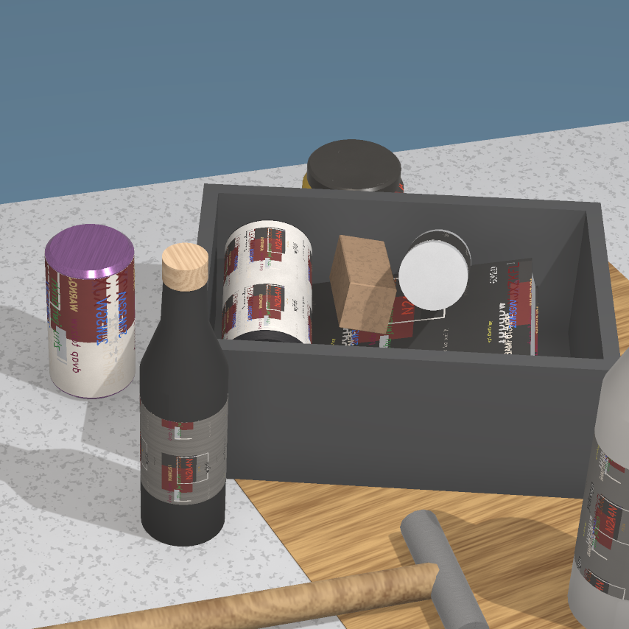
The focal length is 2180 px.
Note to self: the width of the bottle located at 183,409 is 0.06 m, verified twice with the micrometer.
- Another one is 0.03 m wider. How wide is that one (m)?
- 0.09 m.
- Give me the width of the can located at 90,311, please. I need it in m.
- 0.07 m.
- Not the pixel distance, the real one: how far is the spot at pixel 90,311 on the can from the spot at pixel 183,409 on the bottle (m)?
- 0.18 m.
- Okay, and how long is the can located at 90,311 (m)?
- 0.14 m.
